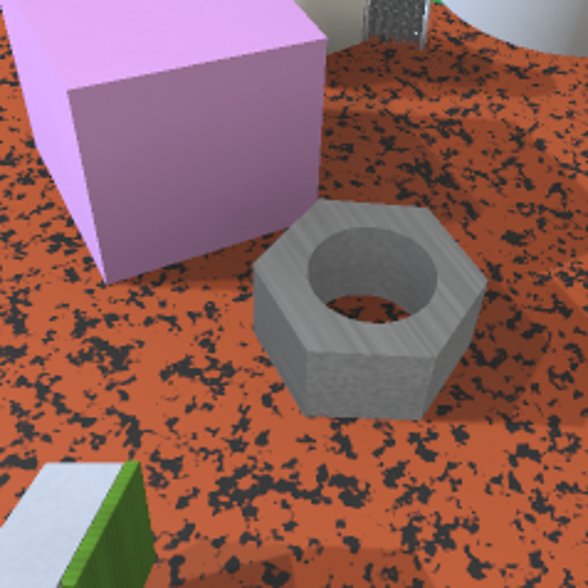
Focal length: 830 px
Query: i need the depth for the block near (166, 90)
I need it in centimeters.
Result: 15
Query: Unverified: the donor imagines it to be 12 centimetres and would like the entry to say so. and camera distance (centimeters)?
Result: 15
